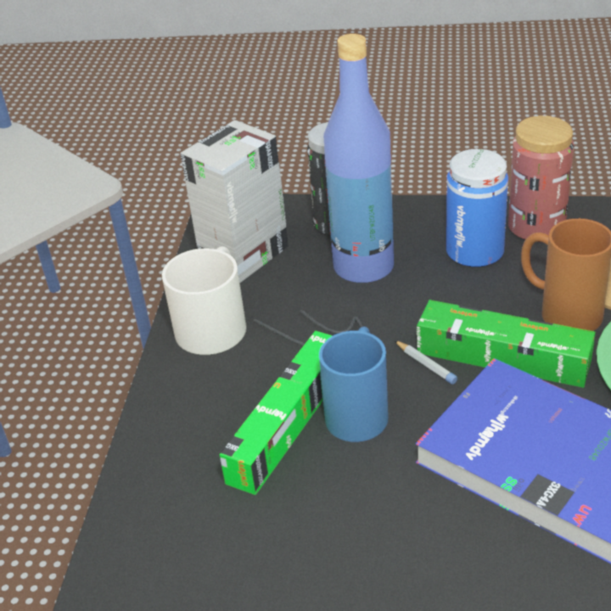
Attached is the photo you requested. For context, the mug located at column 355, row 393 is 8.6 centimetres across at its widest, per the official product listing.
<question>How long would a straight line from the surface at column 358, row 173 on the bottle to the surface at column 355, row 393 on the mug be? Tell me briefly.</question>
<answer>I get 37.6 centimetres.</answer>
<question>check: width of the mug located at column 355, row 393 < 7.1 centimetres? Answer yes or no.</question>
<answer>no</answer>
